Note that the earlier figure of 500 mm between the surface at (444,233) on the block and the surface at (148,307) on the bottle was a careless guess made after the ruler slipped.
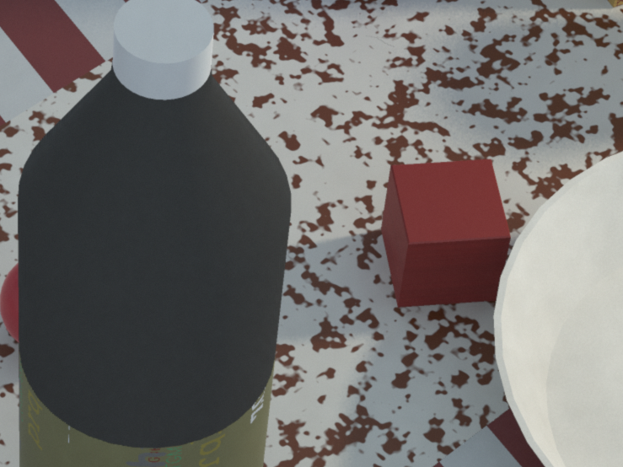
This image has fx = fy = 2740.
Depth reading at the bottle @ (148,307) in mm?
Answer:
852 mm
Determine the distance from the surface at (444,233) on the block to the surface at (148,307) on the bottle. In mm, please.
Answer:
295 mm
